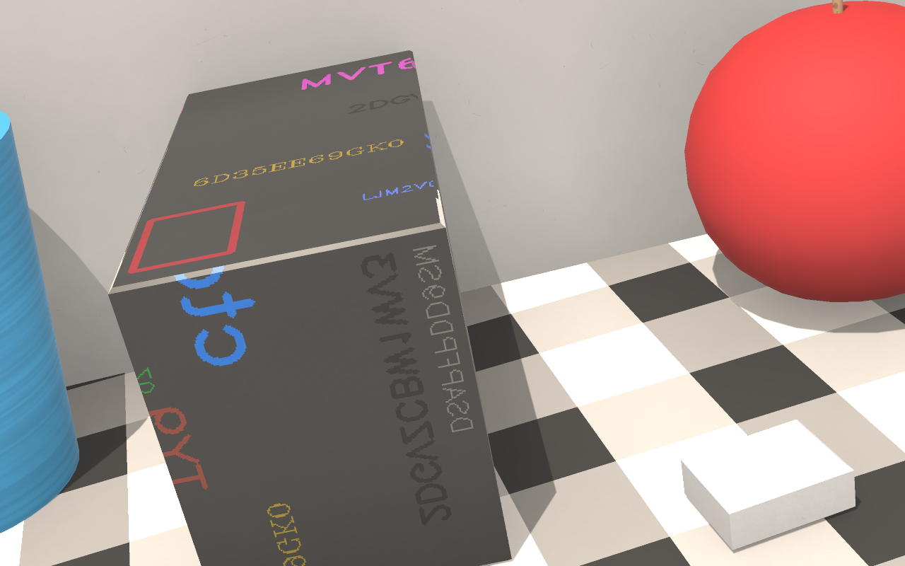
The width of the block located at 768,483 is 31 mm.
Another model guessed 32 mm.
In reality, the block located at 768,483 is 31 mm wide.
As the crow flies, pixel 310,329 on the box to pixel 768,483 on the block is 98 mm.
